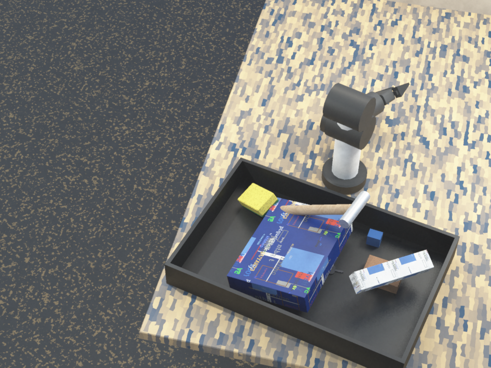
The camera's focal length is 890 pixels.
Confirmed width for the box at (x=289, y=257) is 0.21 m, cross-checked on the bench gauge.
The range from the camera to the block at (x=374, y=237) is 2.18 m.
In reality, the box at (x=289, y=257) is 0.21 m wide.
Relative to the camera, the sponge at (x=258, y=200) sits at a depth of 2.22 m.
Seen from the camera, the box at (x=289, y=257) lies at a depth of 2.08 m.
